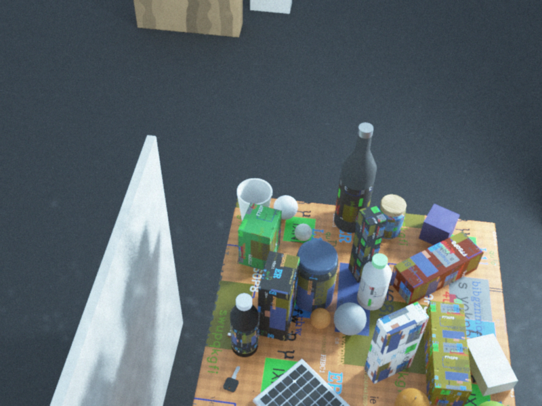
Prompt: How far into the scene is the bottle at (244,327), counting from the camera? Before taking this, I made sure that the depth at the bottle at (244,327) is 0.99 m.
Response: 0.99 m

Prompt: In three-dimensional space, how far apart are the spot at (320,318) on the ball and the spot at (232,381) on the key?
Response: about 0.17 m

